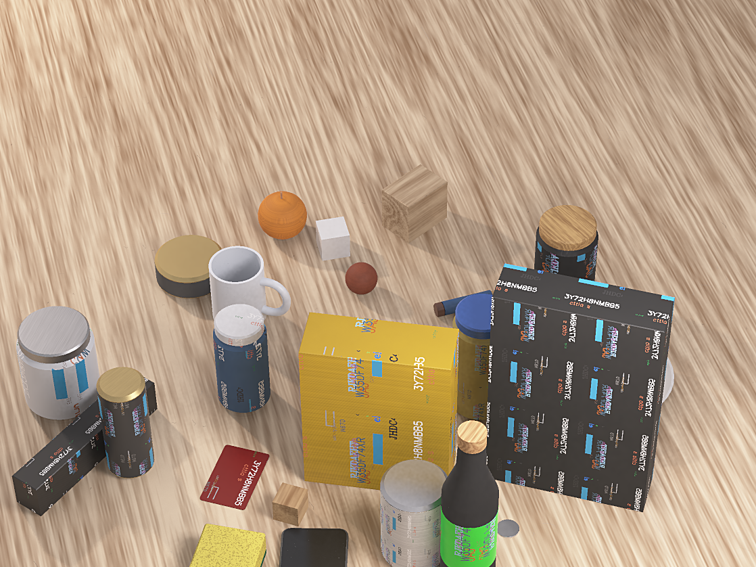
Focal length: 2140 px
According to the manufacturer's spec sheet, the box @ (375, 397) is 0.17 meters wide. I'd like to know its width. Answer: 0.17 meters
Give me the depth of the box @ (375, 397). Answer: Approximately 2.32 meters
